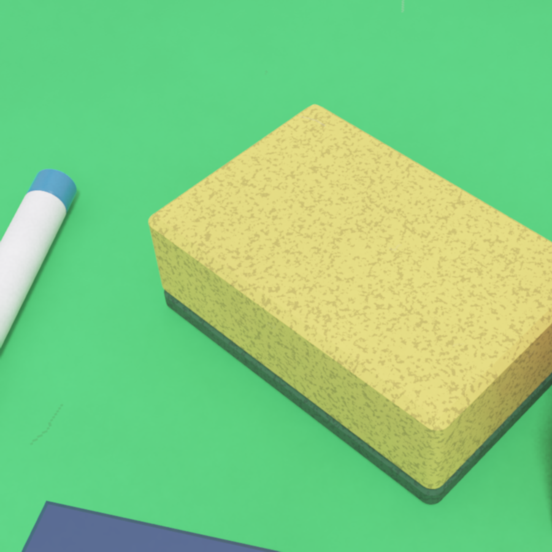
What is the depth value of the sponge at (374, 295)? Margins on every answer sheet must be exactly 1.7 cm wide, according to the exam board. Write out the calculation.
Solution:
True size: about 9.8 cm
Endpoints: (223, 166), (533, 403)
Apparent size = sqrt((533 - 223)^2 + (403 - 166)^2) = 390 px
Focal length: about 1080 px
Distance from the camera = focal length * true size / apparent size = 1080 * 9.8 / 390 = 27.1 cm
